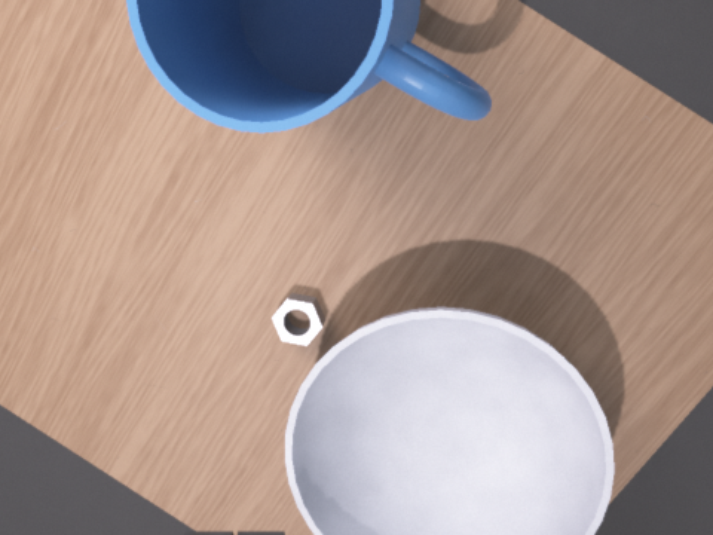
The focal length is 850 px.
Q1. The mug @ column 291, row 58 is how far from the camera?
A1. 34.2 centimeters

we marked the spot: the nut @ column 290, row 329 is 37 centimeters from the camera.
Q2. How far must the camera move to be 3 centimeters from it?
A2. 34 centimeters

